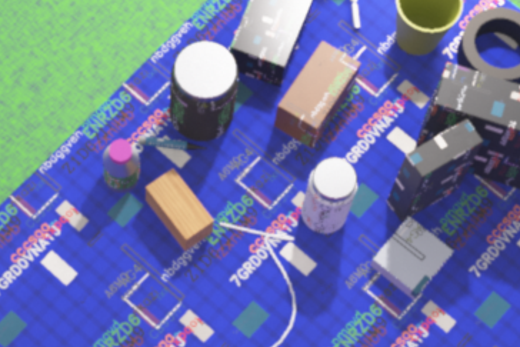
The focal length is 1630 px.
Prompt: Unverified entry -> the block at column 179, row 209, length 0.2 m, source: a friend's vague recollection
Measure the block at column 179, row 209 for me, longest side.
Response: 0.1 m.

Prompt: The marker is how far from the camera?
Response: 2.2 m.

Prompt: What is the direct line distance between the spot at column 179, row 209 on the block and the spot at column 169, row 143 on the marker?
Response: 0.1 m.

